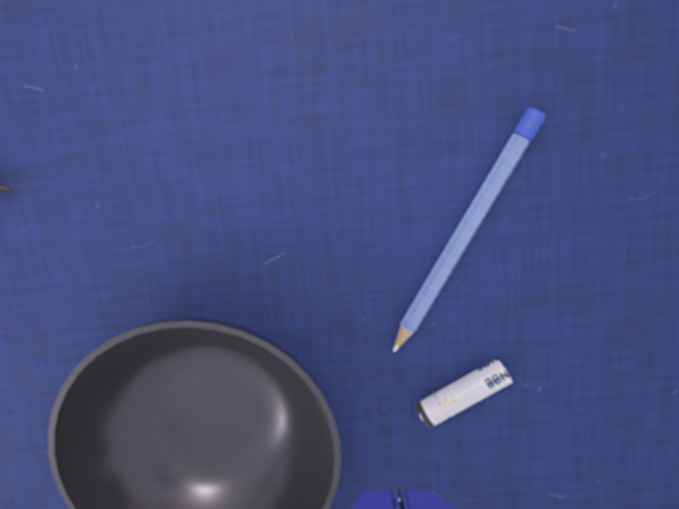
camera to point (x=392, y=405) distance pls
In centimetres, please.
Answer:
Approx. 30.9 cm
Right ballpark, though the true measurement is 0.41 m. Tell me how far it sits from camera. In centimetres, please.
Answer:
41 cm
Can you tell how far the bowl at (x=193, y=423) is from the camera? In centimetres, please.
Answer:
Approx. 40.1 cm
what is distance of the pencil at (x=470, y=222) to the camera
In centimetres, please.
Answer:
Approx. 36.6 cm
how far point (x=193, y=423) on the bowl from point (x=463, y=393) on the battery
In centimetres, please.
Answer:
Approx. 19.6 cm
